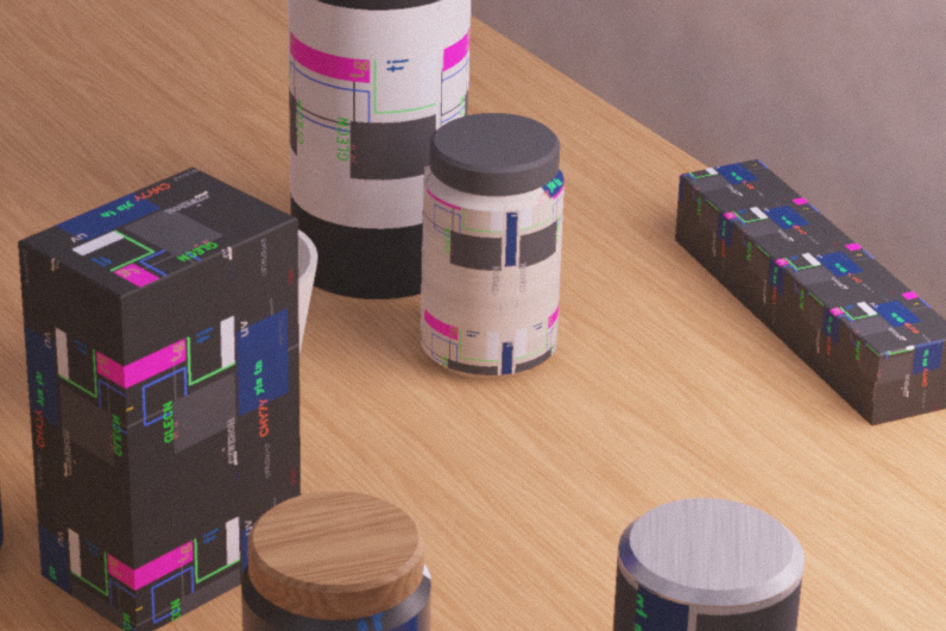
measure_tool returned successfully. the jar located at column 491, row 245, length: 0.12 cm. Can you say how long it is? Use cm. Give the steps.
0.12 cm can't be right, so I'll go by the picture.
Depth: about 133.9 cm
Endpoints: (489, 379), (495, 113)
Size in the image = sqrt((495 - 489)^2 + (379 - 113)^2) = 266 px
Focal length: about 2870 px
Real size = depth * size in the image / focal length = 133.9 * 266 / 2870 = 12.4 cm
